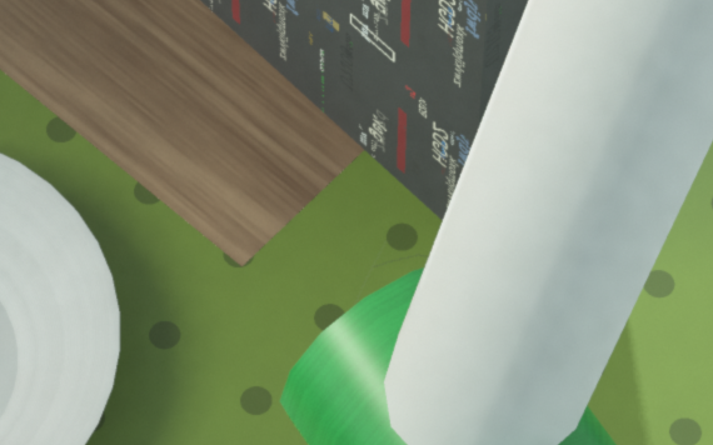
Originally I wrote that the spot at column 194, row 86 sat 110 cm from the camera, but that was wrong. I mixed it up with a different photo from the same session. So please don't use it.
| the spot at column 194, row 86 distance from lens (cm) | 115 |
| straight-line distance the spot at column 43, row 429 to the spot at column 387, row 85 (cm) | 14.2 |
